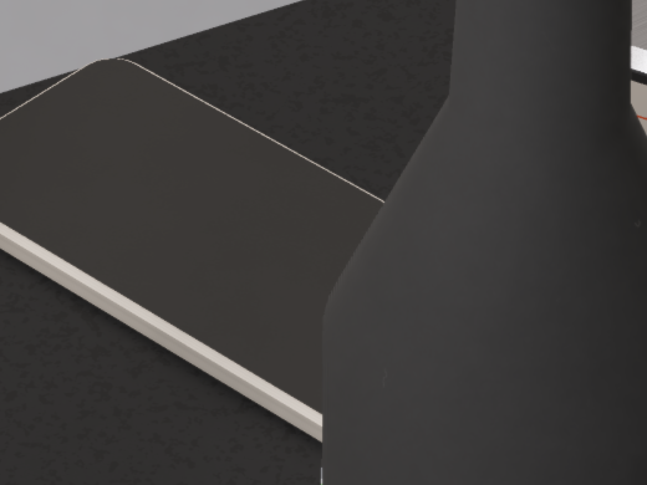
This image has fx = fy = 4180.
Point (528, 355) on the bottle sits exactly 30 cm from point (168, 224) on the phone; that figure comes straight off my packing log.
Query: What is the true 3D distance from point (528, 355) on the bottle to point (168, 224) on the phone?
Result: 30 cm
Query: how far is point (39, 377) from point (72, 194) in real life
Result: 5.4 cm
